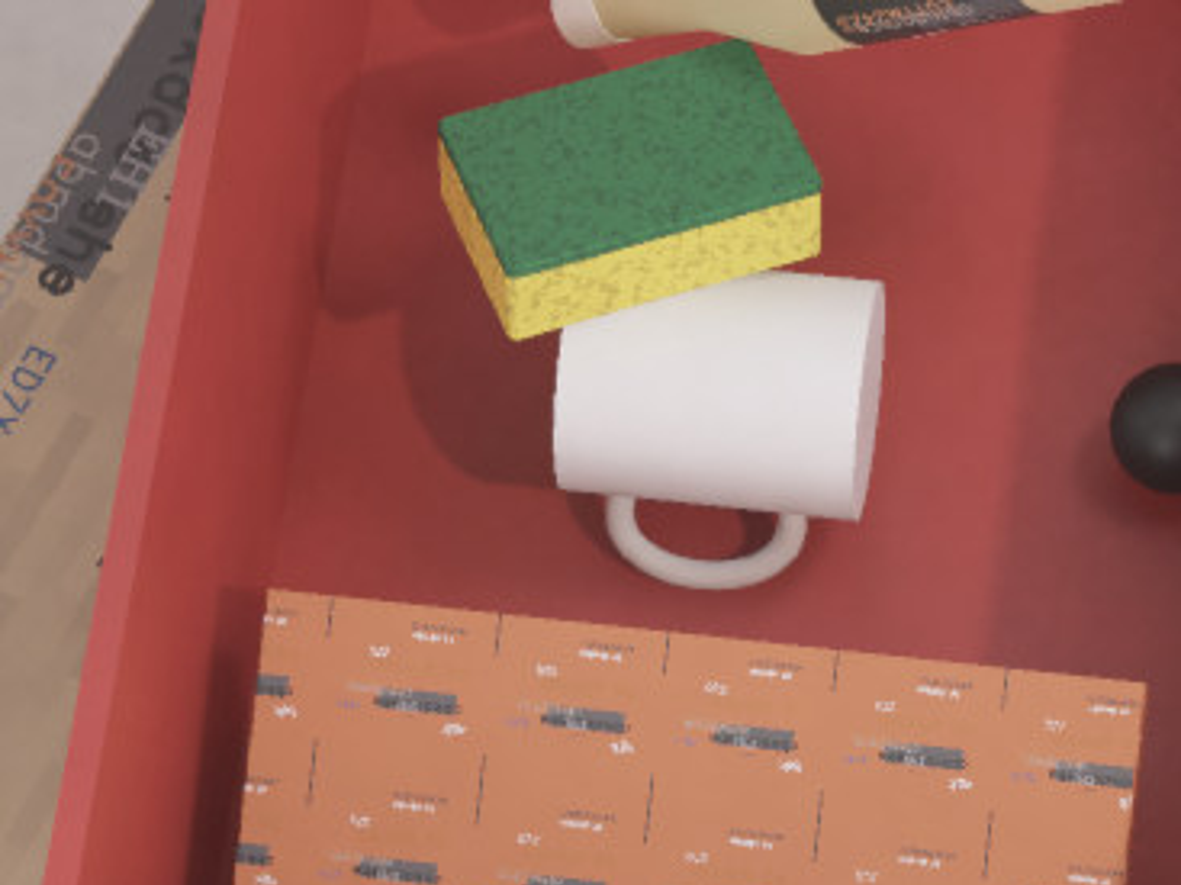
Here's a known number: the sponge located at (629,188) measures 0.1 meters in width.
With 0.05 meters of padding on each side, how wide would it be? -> 0.2 meters
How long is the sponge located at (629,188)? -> about 0.15 meters
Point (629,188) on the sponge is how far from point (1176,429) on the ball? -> about 0.26 meters
